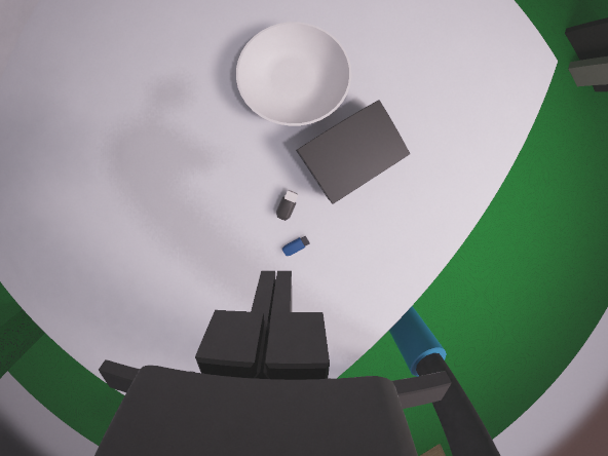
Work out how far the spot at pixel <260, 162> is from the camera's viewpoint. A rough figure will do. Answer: It's 36 centimetres away.
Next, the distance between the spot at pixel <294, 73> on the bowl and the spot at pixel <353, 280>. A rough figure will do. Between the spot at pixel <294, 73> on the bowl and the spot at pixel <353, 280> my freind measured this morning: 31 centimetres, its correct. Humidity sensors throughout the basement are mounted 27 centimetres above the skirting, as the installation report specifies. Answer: Straight line: 31 centimetres.
